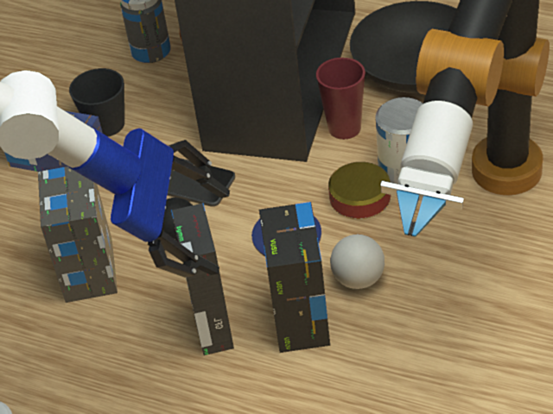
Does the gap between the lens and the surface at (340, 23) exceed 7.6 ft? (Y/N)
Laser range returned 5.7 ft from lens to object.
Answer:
N
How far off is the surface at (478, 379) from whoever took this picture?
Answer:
Depth: 4.3 ft.
